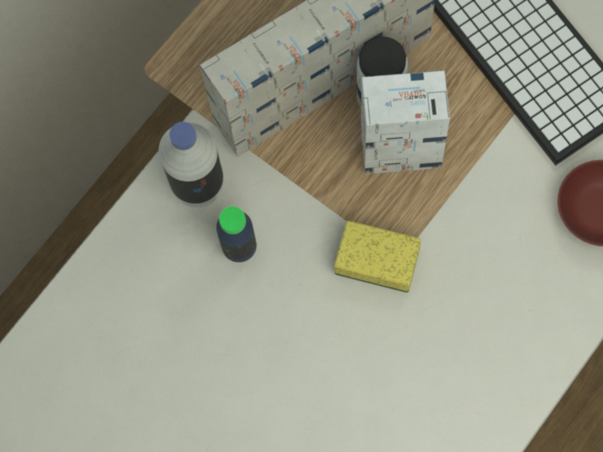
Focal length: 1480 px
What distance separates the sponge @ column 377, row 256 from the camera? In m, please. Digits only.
1.77

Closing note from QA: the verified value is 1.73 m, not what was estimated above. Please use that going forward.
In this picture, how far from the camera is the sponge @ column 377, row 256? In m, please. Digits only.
1.73

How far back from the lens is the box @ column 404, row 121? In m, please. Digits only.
1.64

